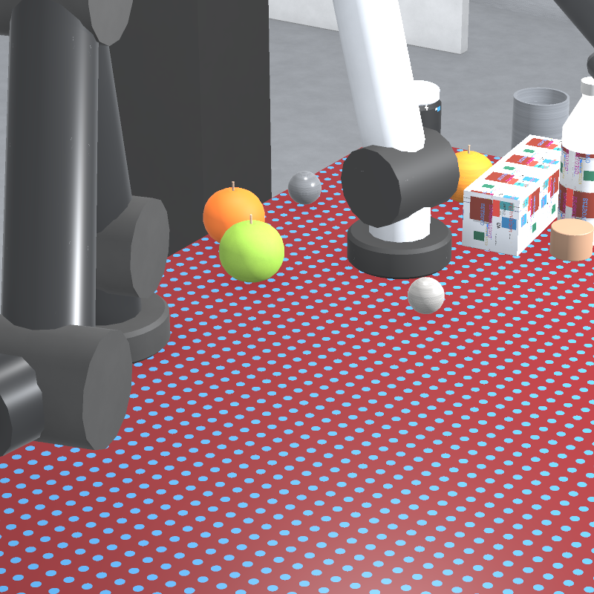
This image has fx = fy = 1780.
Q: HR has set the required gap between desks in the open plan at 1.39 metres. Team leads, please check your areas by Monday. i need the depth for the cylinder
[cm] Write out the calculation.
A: Actual size ≈ 4.8 cm
Edges: (550, 238), (593, 241)
Apparent size = sqrt((593 - 550)^2 + (241 - 238)^2) = 43 px
Depth = focal length * actual size / apparent size = 1780 * 4.8 / 43 = 198.7 cm
